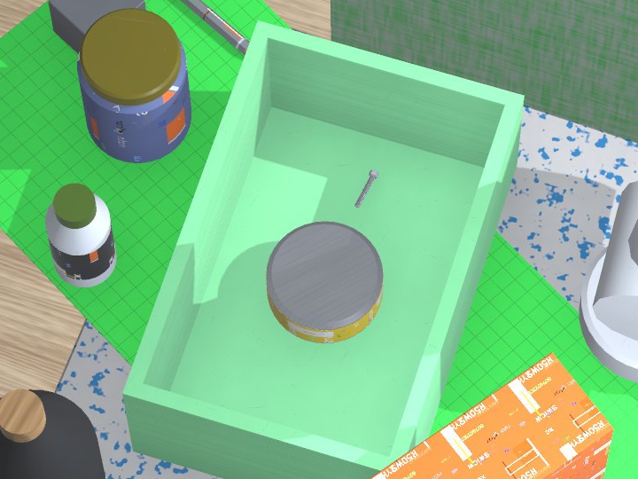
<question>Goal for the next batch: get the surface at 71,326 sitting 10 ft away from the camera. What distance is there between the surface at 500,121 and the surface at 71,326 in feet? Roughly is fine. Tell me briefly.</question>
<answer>Approximately 4 ft.</answer>
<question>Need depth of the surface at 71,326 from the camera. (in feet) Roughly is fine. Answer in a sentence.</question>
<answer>It's 11 ft away.</answer>
